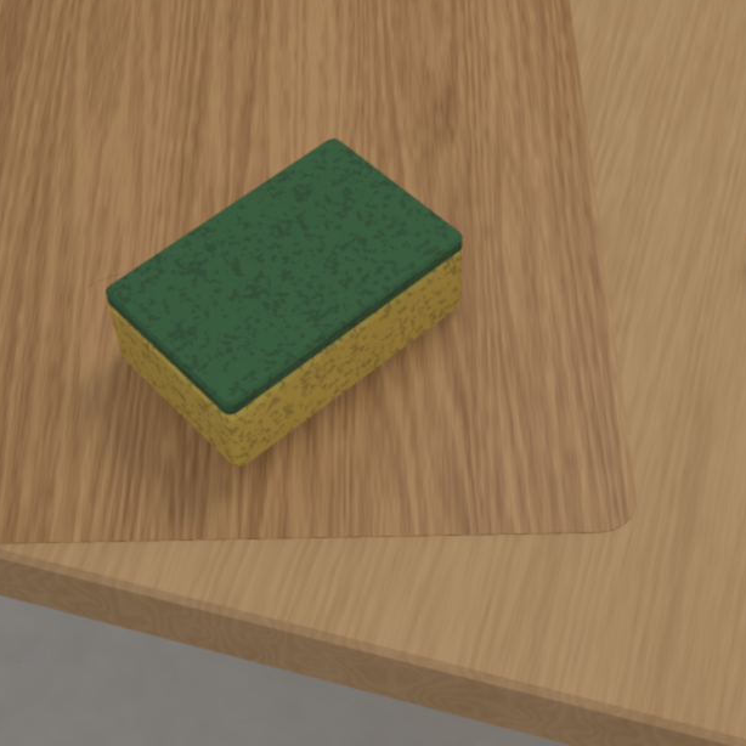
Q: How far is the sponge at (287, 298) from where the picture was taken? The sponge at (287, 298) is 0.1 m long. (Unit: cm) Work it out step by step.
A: Physical size ~ 10.0 cm (given)
Endpoints: (157, 390), (415, 199)
Apparent size = sqrt((415 - 157)**2 + (390 - 199)**2) = 321 px
Focal length ~ 1580 px
Depth = focal length * physical size / apparent size = 1580 * 10.0 / 321 = 49.2 cm
